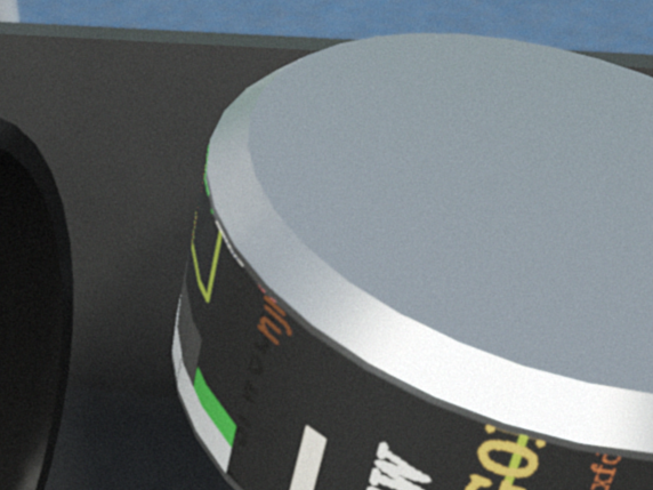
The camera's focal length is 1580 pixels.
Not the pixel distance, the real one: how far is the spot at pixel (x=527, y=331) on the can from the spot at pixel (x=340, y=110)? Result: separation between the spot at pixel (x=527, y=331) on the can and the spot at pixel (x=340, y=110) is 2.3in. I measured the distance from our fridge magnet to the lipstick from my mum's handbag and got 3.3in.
2.3in
